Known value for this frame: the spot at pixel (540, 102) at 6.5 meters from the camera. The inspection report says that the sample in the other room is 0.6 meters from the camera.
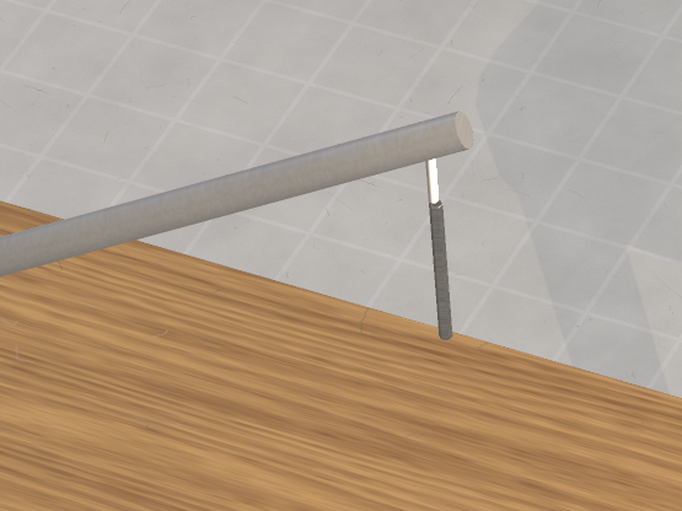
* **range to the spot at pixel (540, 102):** 6.5 meters.
